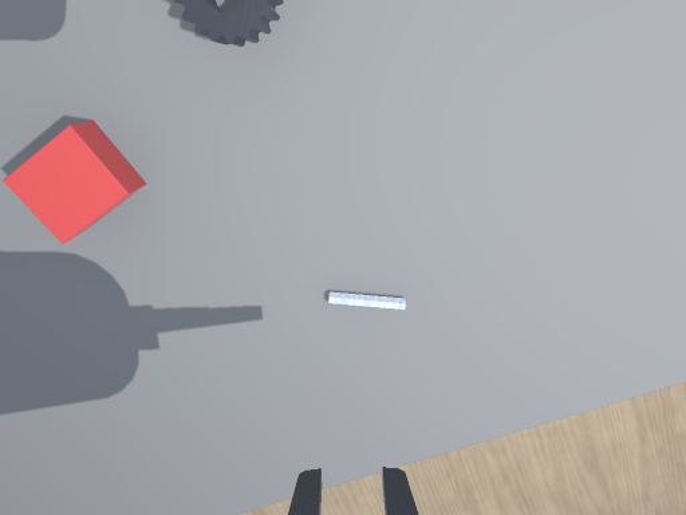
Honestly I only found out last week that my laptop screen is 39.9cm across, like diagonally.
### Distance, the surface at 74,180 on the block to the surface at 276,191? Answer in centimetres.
about 7 cm

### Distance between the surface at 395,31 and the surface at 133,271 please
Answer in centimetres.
about 13.6 cm

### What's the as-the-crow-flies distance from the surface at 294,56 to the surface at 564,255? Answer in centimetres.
about 12.9 cm

